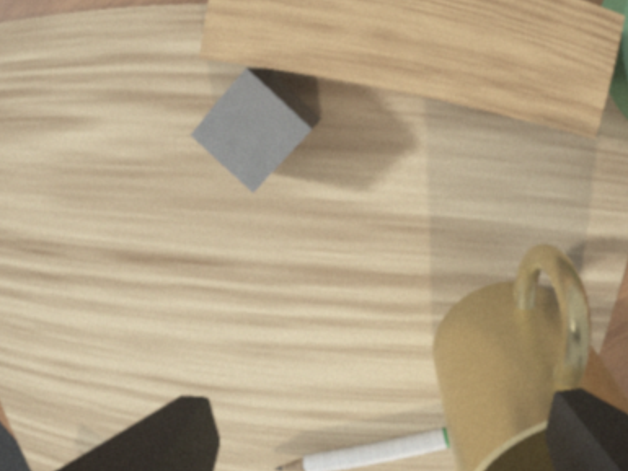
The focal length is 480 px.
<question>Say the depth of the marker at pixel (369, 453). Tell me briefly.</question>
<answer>Somewhere near 0.247 metres.</answer>
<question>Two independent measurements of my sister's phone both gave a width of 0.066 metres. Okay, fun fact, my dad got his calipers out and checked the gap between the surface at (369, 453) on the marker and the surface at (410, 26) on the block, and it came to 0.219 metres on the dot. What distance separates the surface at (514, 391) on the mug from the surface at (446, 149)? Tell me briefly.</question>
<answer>I get 0.104 metres.</answer>
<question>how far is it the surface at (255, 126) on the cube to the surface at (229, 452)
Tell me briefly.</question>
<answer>It comes to 0.205 metres.</answer>
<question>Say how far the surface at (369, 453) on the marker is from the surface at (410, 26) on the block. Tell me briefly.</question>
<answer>0.219 metres, going by the figure you gave.</answer>
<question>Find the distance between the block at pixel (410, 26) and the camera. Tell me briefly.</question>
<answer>0.132 metres.</answer>
